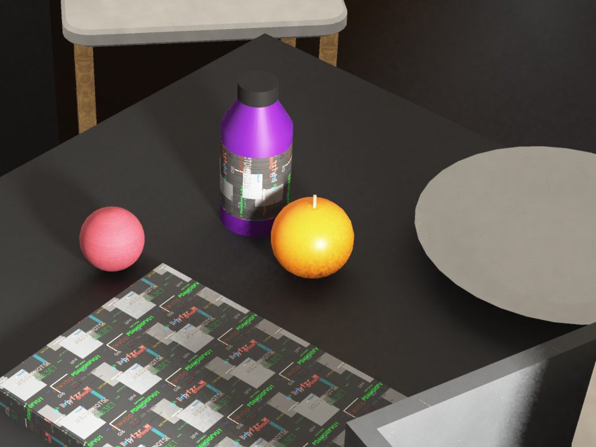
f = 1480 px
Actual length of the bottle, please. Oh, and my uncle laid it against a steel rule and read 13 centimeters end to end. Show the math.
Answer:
Physical size ~ 13.0 cm (given)
There's nothing to calculate: the length is 13.0 cm.
